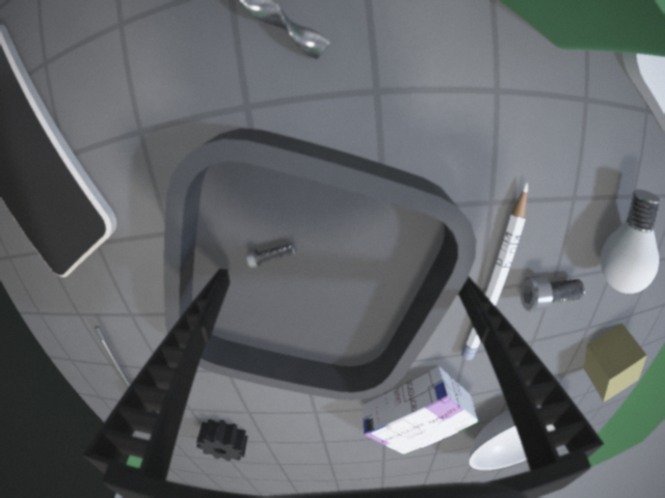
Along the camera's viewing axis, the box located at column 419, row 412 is 17.4 centimeters out.
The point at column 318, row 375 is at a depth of 17.2 centimeters.
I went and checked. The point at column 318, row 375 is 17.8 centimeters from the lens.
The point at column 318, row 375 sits 17.8 centimeters from the camera.
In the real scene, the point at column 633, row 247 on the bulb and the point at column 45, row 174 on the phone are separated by 30.5 centimeters, point to point.
